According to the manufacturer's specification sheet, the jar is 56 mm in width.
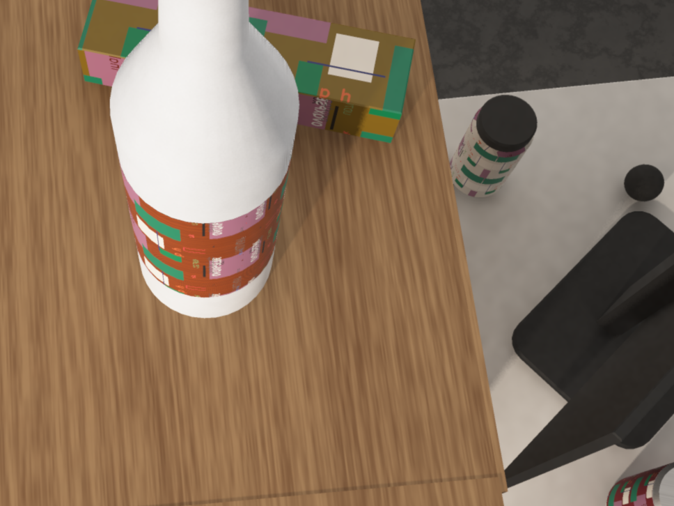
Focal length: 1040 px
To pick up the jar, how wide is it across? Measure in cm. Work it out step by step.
Actual size ≈ 5.6 cm (given)
So the width is 5.6 cm.
